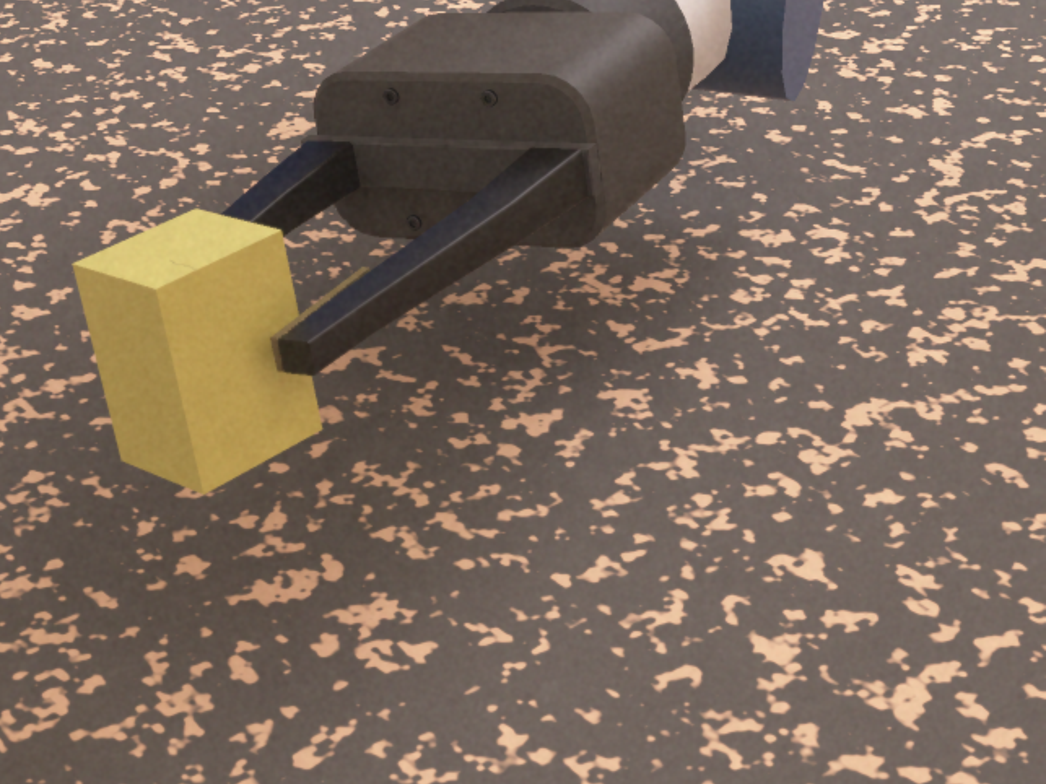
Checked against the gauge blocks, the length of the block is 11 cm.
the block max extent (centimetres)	11
